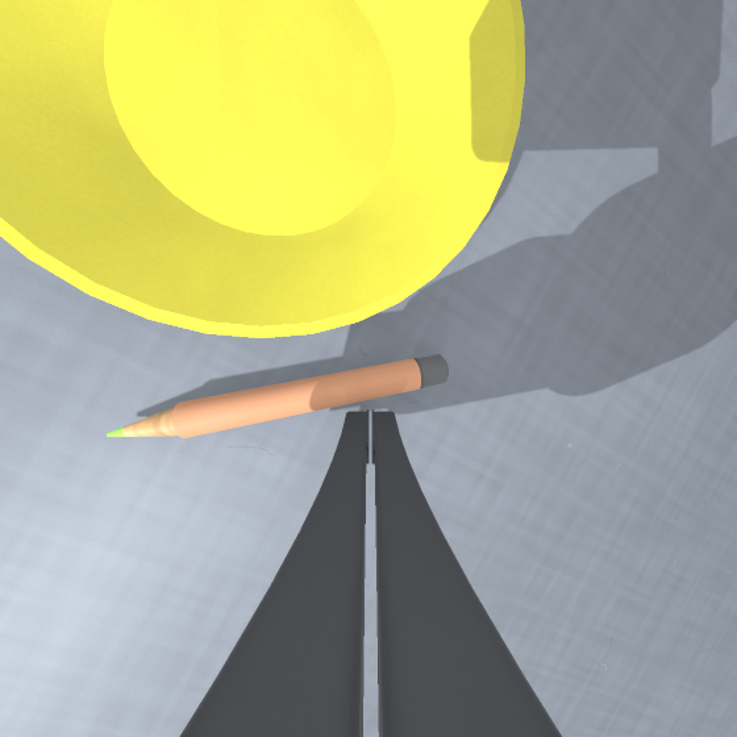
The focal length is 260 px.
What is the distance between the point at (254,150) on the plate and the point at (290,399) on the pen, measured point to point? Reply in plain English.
Estimated: 74 mm.
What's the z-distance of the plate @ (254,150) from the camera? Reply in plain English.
The depth is 75 mm.
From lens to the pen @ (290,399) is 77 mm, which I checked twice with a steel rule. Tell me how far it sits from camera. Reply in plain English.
77 mm.
